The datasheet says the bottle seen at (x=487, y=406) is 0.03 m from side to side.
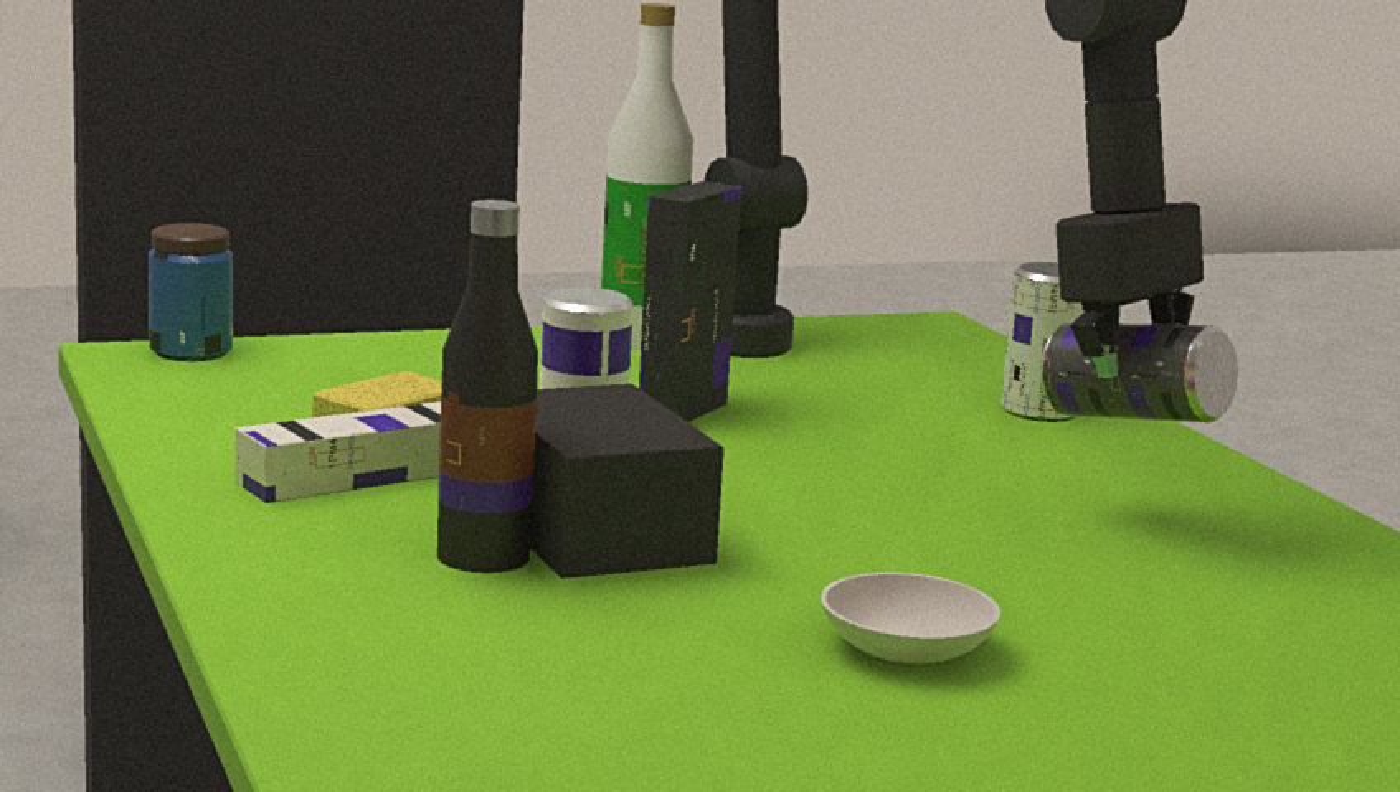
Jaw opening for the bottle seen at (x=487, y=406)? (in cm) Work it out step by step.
Physical span ≈ 3.0 cm (given)
Answer: 3.0 cm
